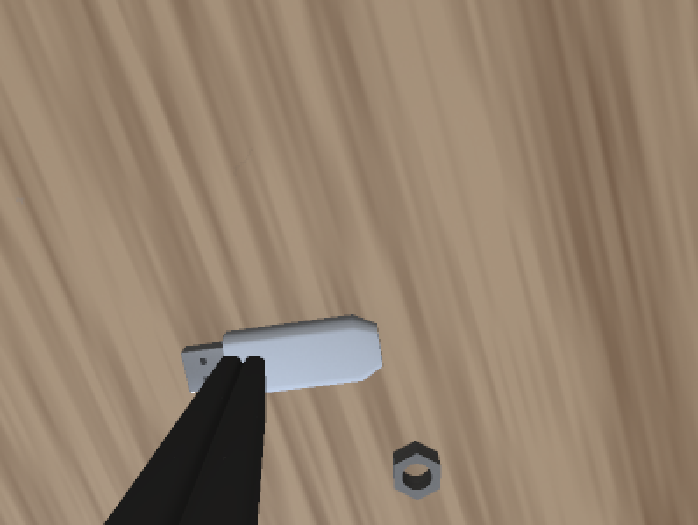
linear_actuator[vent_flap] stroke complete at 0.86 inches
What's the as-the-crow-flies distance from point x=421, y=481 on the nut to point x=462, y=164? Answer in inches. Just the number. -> 3.5
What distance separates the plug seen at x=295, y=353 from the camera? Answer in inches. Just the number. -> 6.7
